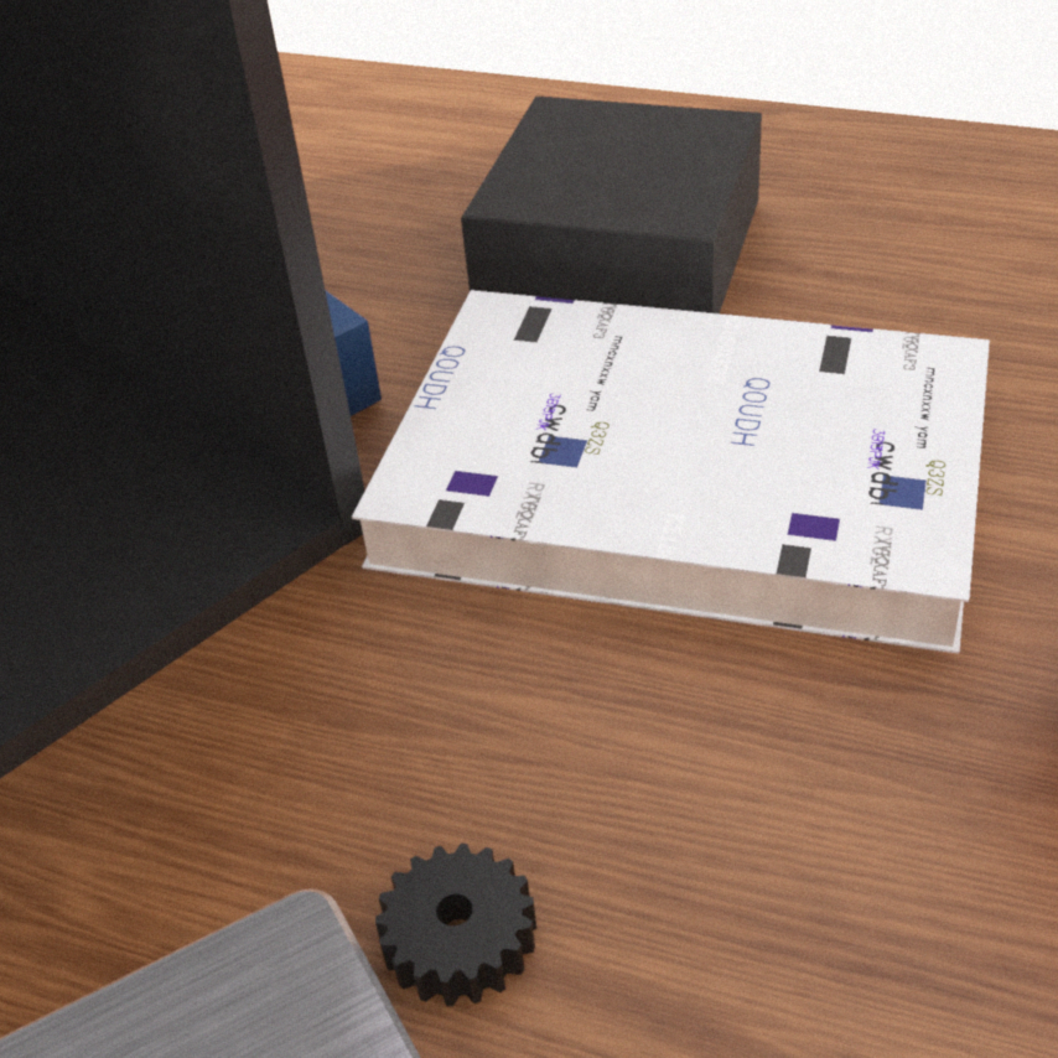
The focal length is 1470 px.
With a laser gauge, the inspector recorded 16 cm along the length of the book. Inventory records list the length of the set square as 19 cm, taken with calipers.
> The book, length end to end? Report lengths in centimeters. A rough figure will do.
16 cm
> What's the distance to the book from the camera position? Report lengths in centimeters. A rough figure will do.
40 cm
